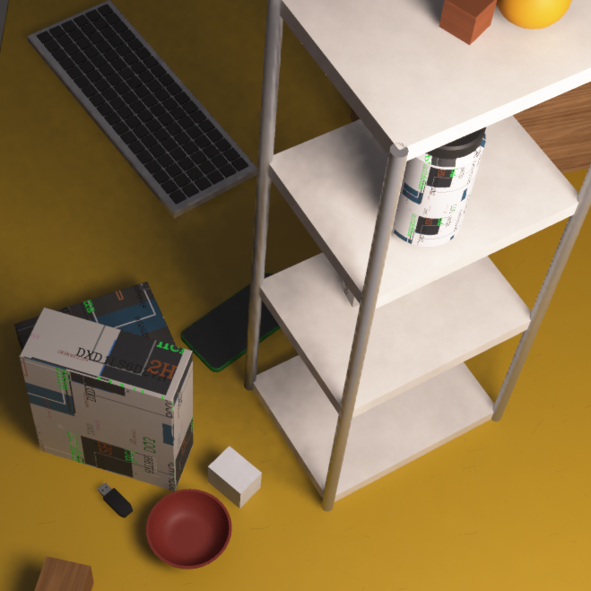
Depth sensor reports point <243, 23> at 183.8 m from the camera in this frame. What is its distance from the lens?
It looks closer to 183.8 cm, so I'd double-check that 183.8 m.
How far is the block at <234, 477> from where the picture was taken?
141.4 cm
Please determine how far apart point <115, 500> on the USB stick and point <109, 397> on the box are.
17.4 cm
